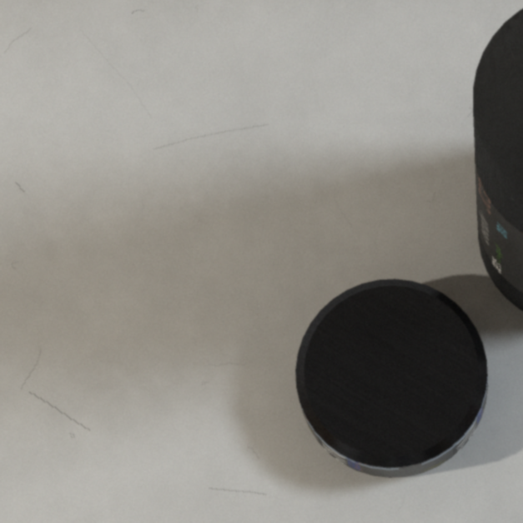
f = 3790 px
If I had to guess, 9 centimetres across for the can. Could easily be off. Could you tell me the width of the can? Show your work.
Depth ≈ 167.0 cm
Endpoints: (296, 385), (487, 371)
Size in pixels = √((487 − 296)² + (385 − 371)²) = 192 px
True size = depth × size in pixels ÷ focal length = 167.0 × 192 ÷ 3790 = 8.5 cm
